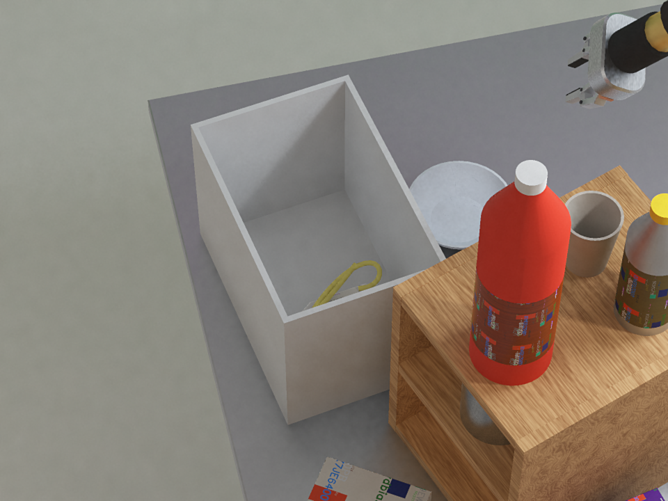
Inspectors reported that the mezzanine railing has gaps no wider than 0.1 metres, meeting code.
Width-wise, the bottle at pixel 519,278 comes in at 0.09 metres.
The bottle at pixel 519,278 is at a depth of 2.14 metres.
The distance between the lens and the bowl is 2.79 metres.
